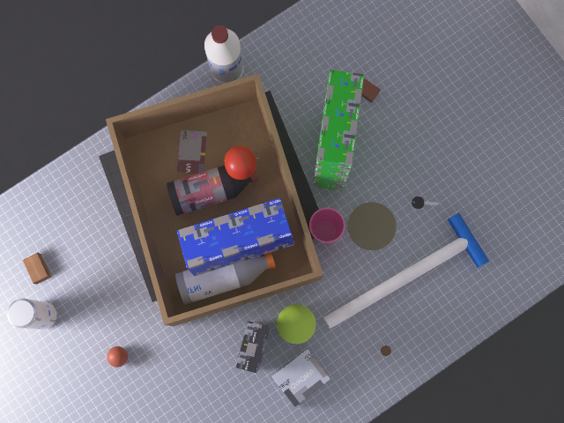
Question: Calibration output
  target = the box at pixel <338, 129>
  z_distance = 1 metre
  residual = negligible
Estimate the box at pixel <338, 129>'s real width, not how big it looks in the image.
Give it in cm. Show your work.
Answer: Depth ≈ 100.0 cm (as stated)
Opposite edges: (320, 128), (355, 133)
Size in the image = √((355 − 320)² + (133 − 128)²) = 35 px
Focal length ≈ 790 px
Physical size = depth × size in the image ÷ focal length = 100.0 × 35 ÷ 790 = 4.4 cm
